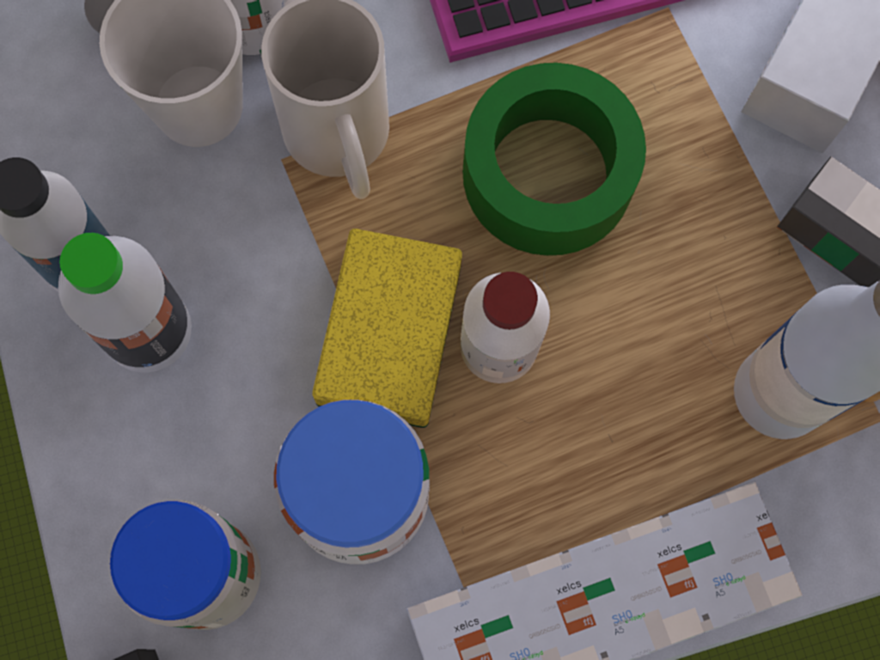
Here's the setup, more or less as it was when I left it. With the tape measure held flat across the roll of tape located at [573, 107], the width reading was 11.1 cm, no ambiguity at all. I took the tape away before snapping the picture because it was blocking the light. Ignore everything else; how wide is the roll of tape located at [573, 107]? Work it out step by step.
Physical size = 11.1 cm, as given
So the width is 11.1 cm.
